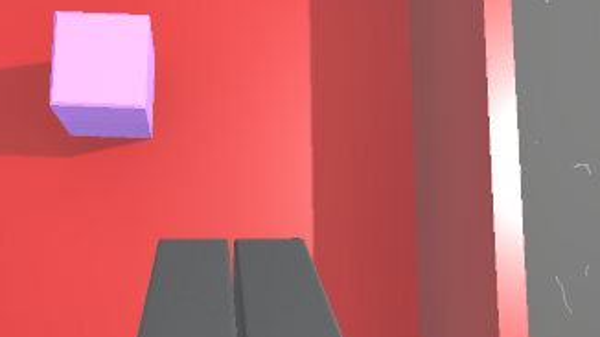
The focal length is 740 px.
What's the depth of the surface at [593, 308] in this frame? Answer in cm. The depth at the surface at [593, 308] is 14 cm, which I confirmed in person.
14 cm
